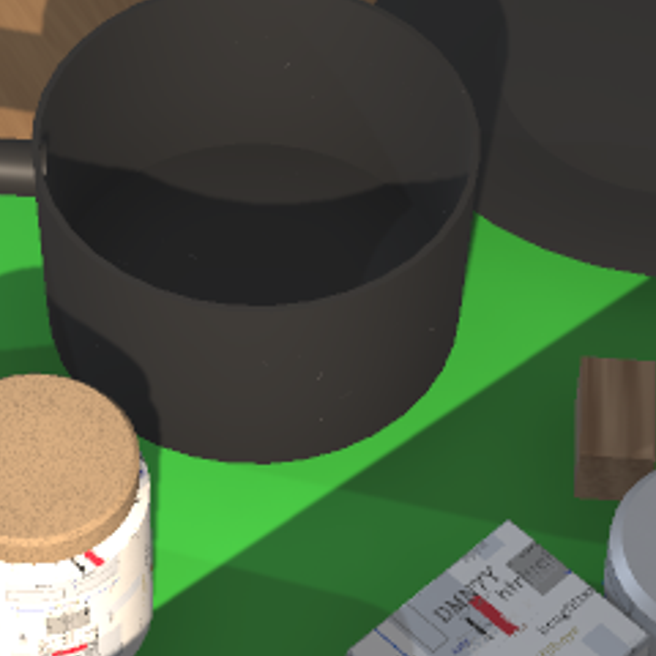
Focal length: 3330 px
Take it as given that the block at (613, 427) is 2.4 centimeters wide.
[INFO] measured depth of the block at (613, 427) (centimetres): 104.5
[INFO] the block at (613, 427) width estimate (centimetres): 2.4
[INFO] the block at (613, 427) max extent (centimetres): 4.4
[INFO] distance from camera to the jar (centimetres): 94.7
